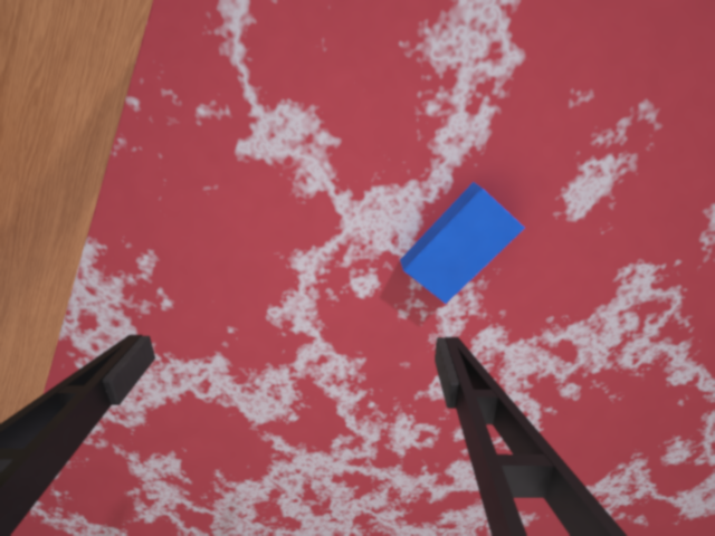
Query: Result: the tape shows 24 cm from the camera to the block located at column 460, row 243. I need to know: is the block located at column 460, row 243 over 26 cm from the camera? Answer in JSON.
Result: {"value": false}
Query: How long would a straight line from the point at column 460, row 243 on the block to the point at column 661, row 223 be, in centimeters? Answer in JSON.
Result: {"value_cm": 13.9}
